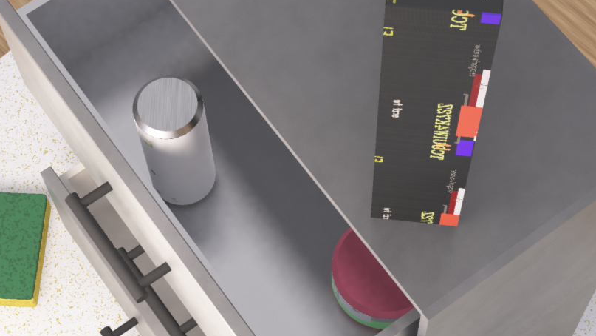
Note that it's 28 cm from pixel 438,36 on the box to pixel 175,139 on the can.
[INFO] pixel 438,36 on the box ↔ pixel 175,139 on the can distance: 28 cm.
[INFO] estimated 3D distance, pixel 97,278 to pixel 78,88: 35 cm.
